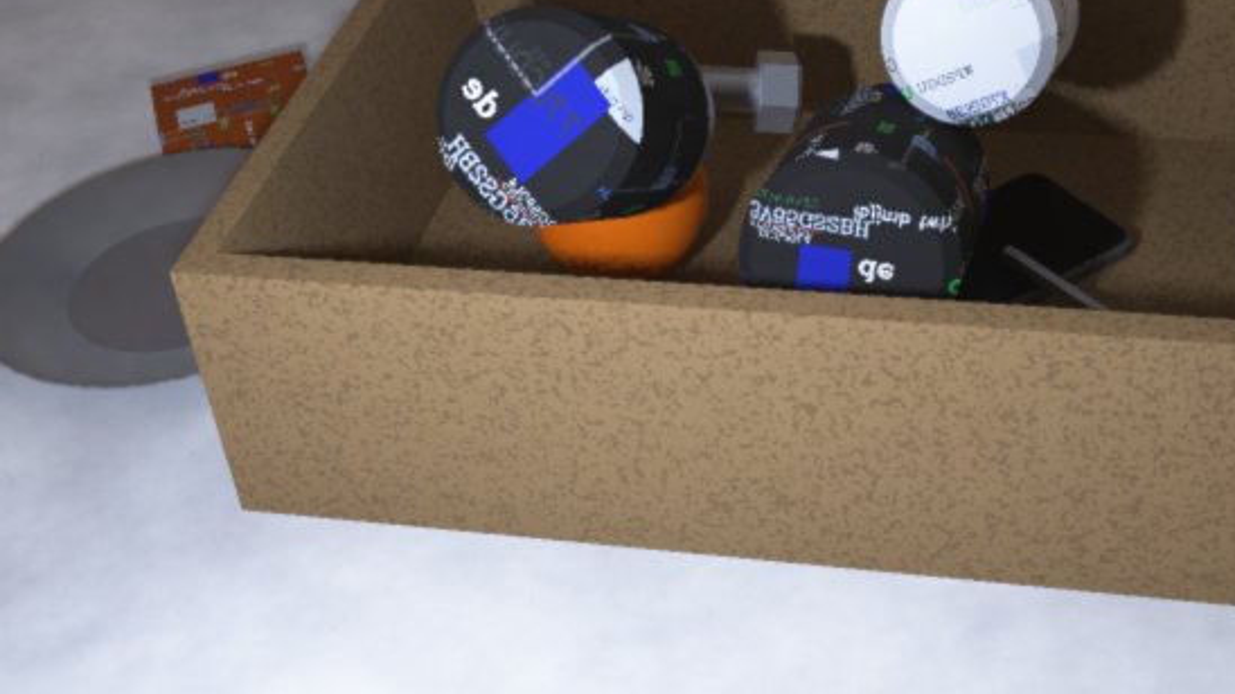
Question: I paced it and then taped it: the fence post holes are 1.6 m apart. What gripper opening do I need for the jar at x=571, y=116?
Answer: roughly 0.079 m

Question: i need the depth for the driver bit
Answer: roughly 0.917 m

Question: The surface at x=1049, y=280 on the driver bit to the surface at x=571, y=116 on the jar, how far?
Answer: roughly 0.23 m

